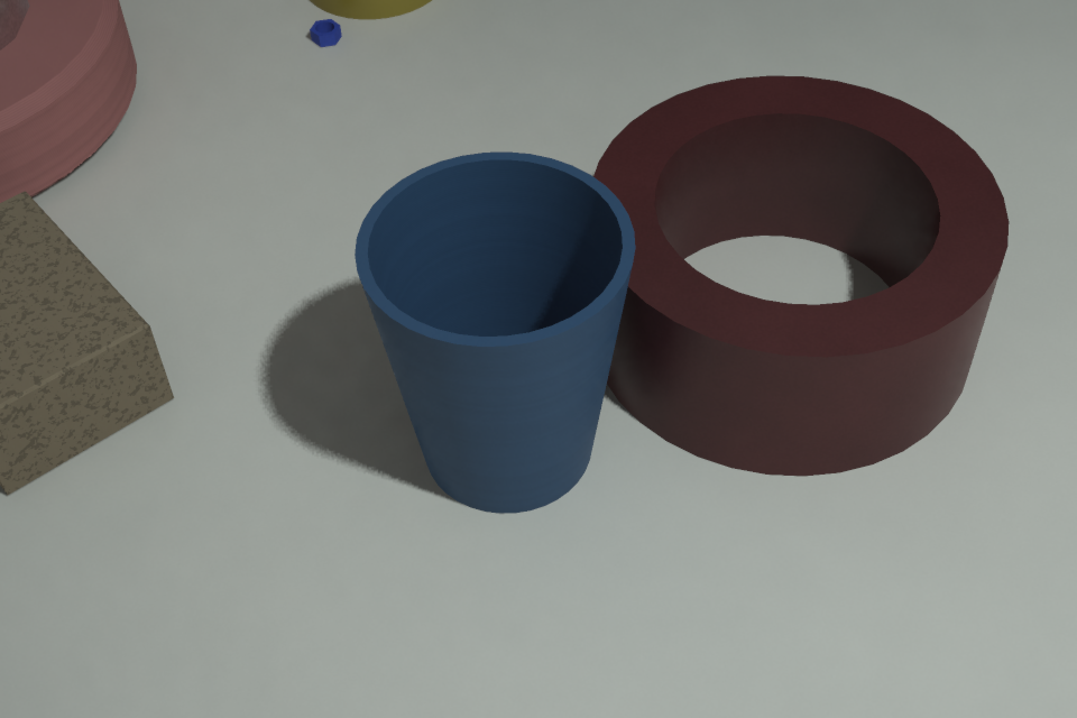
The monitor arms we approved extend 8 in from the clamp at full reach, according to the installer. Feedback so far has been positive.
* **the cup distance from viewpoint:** 15 in
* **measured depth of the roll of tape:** 17 in
